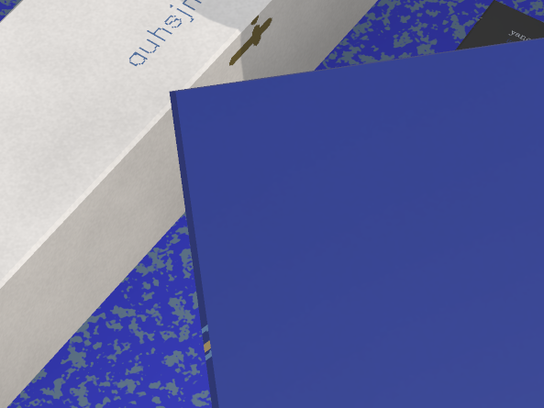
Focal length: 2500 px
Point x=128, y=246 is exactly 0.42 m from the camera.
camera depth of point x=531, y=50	0.247 m.
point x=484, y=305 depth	0.23 m.
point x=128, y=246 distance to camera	0.42 m.
